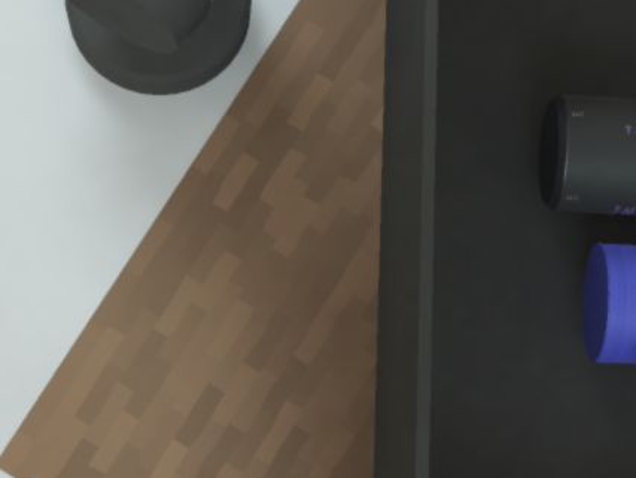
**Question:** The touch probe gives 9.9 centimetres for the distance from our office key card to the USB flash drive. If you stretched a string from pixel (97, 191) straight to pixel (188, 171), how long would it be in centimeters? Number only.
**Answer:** 5.9

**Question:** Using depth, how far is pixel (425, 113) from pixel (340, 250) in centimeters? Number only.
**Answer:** 22.3

